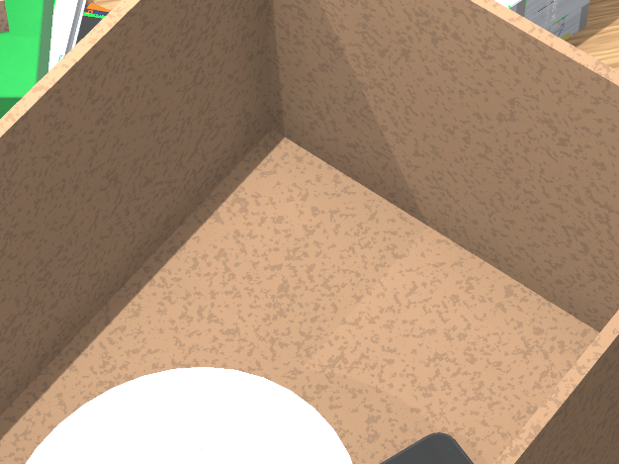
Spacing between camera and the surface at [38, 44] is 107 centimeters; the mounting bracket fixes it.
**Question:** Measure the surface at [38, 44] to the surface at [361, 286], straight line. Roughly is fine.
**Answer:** About 18 centimeters

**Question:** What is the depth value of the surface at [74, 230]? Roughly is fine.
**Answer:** About 102 centimeters

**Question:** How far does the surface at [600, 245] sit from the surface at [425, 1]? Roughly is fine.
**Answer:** About 13 centimeters

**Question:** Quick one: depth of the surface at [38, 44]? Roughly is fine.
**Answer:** 107 centimeters

